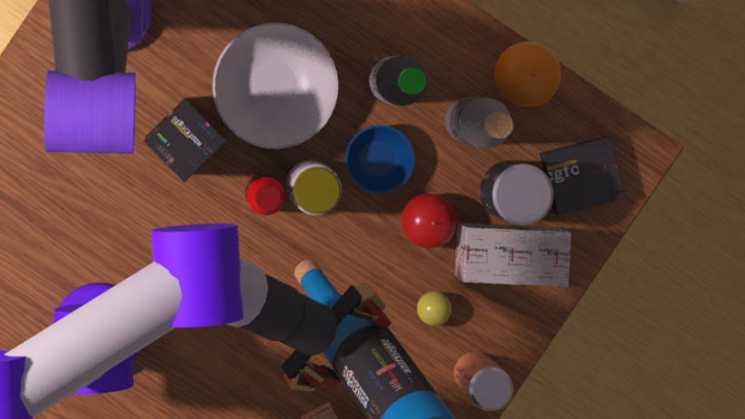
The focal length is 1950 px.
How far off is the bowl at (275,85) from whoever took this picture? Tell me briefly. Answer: 8.1 ft, roughly.
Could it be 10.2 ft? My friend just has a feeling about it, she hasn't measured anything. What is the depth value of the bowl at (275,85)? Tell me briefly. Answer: About 8.1 ft from the camera.
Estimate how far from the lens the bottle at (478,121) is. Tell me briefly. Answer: 7.5 ft or so.
